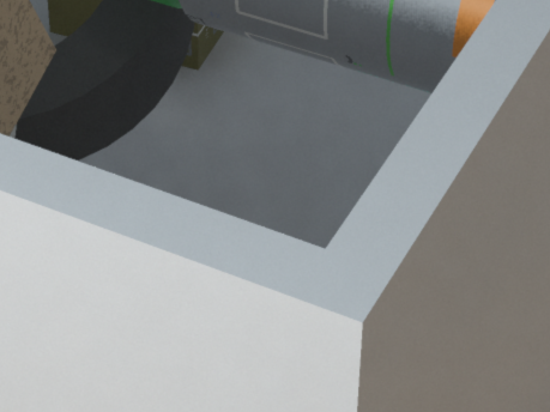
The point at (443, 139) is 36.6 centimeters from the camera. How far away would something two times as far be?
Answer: Going by the figure you gave, it's 73.2 centimeters.
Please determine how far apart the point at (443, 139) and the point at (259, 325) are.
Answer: The 3D distance between the point at (443, 139) and the point at (259, 325) comes to 5.3 centimeters.
